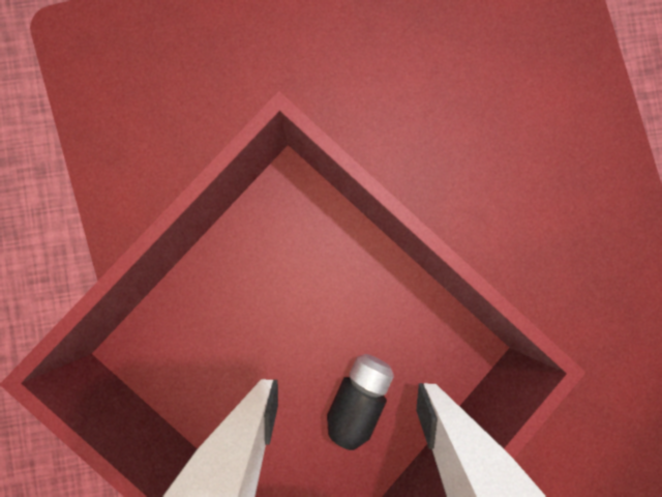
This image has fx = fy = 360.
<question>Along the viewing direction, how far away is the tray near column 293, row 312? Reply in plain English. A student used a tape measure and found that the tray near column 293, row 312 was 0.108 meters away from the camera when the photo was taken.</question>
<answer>0.108 meters from the camera.</answer>
